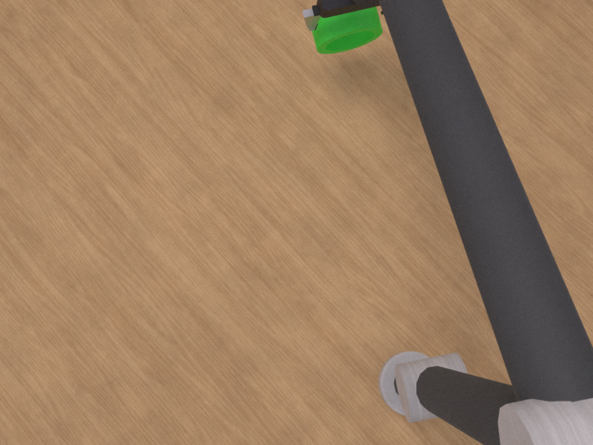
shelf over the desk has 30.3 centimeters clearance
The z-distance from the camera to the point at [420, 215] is 108.3 centimeters.
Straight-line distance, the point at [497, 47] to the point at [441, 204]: 31.7 centimeters.
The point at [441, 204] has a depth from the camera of 108.7 centimeters.
